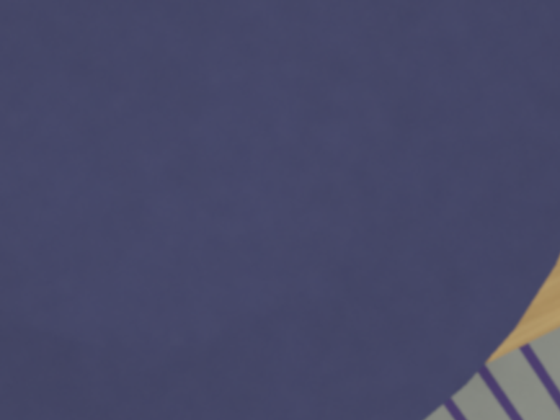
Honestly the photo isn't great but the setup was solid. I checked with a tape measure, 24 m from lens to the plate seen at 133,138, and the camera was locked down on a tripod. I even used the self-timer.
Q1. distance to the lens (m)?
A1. That 24 m doesn't fit this picture. I'd estimate 0.18 m.

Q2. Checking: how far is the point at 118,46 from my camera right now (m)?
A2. Depth: 0.18 m.

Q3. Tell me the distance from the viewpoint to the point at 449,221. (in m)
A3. Its depth is about 0.2 m.

